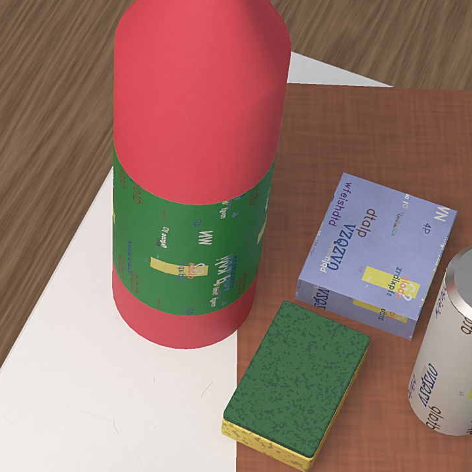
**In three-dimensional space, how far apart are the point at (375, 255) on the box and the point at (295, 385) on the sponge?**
10.4 centimetres

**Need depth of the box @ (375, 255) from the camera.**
100 centimetres

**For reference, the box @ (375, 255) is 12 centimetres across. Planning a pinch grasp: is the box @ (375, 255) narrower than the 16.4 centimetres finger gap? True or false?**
true

